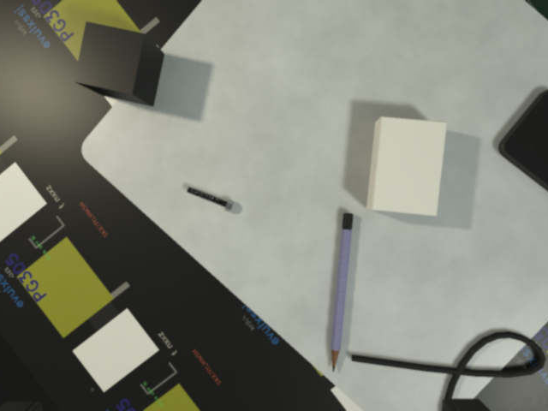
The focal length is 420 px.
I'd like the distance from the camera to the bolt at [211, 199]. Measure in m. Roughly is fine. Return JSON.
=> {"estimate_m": 0.38}
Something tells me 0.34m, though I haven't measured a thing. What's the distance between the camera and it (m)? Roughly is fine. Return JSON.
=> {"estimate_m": 0.38}
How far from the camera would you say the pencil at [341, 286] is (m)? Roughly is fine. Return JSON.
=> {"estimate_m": 0.37}
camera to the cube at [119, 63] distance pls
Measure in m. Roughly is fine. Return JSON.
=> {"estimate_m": 0.34}
